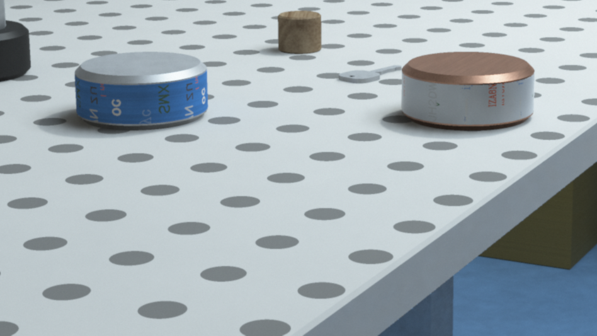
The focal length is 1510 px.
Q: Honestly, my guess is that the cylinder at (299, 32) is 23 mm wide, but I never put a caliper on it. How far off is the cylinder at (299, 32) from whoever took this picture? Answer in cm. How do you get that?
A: True size: about 3.3 cm
Edges: (278, 32), (320, 32)
Size in the image = 320 - 278 = 42 px
Distance = focal length * true size / size in the image = 1510 * 3.3 / 42 = 118.6 cm
